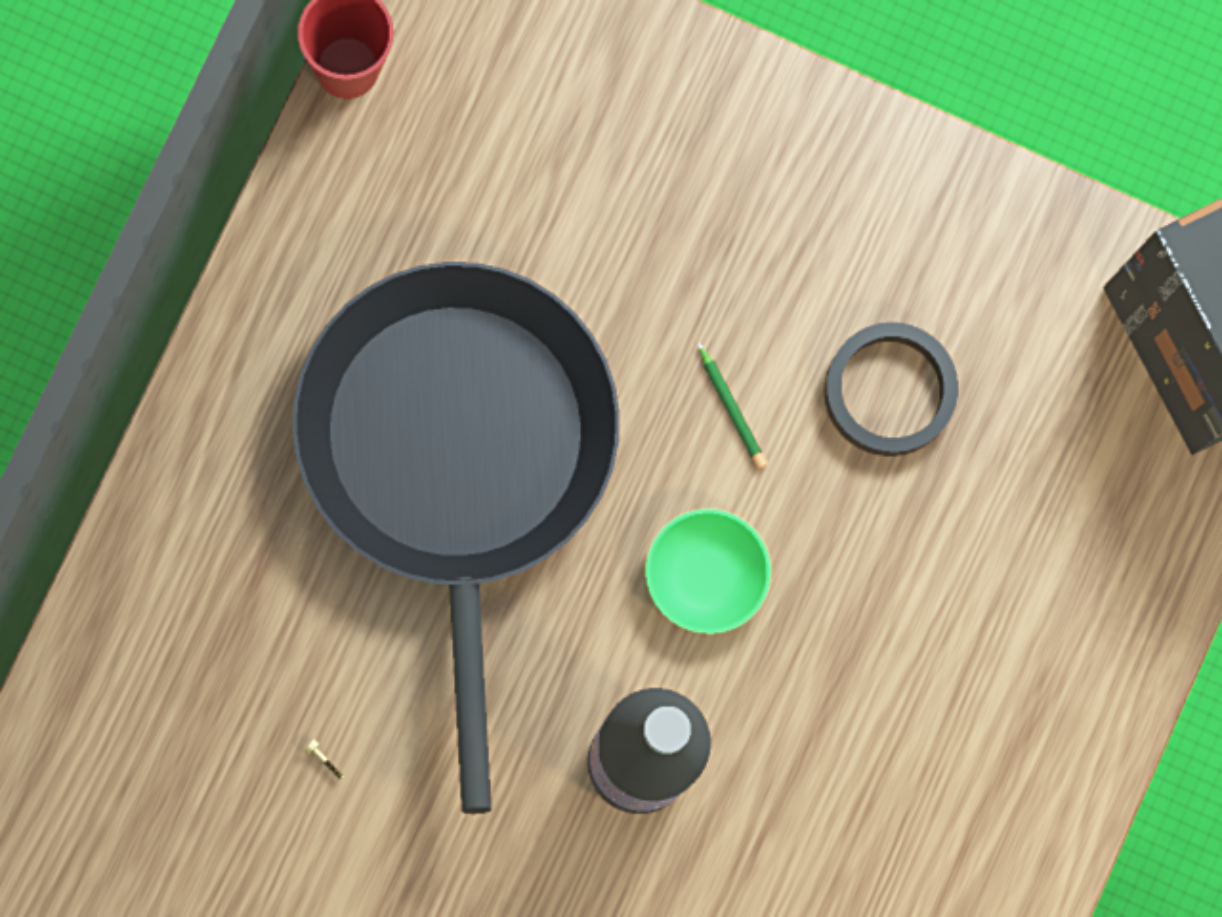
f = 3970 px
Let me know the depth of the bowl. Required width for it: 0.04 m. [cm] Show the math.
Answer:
Real span ≈ 9.0 cm
Edge pixels: (648, 570), (770, 570)
Span in the image = 770 - 648 = 122 px
Depth = focal length × real span / span in the image = 3970 × 9.0 / 122 = 292.9 cm
